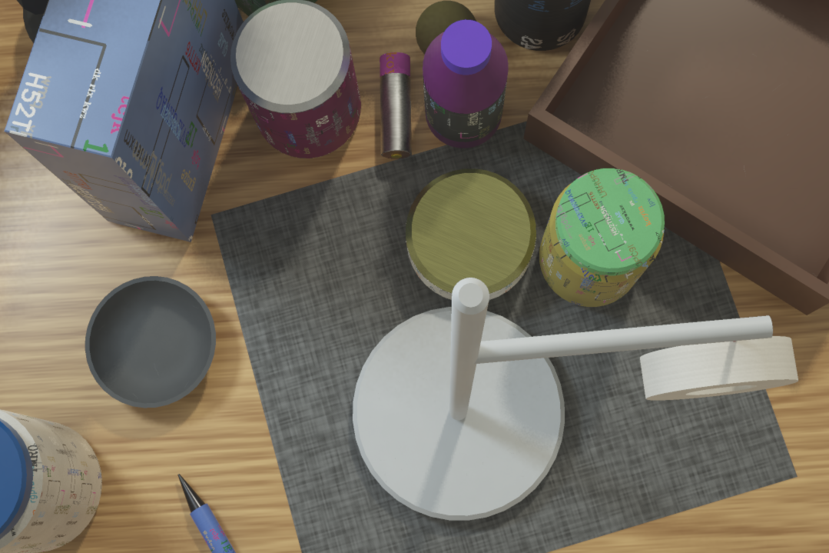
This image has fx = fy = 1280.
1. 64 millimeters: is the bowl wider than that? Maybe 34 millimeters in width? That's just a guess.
Yes.
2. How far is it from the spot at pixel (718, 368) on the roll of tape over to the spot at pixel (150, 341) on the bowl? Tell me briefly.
Roughly 426 millimeters in a straight line.
